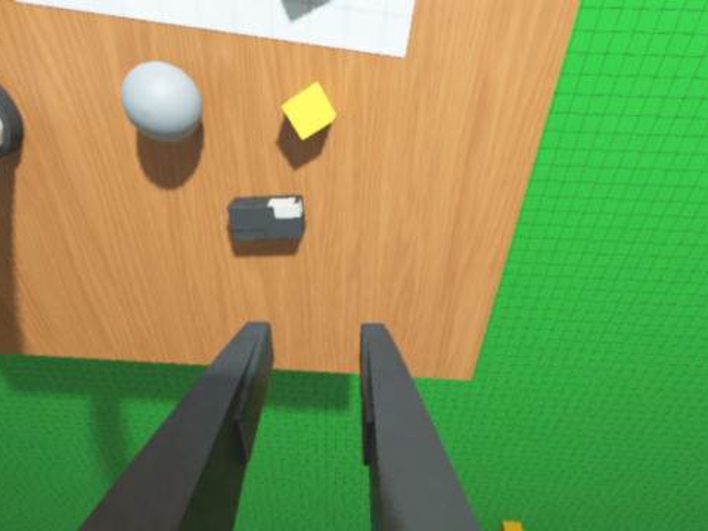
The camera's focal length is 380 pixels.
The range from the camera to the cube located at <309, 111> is 33.9 cm.
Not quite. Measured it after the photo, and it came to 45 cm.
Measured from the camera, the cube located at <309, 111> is 45 cm away.
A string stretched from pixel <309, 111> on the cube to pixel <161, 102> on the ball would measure 16.4 cm.
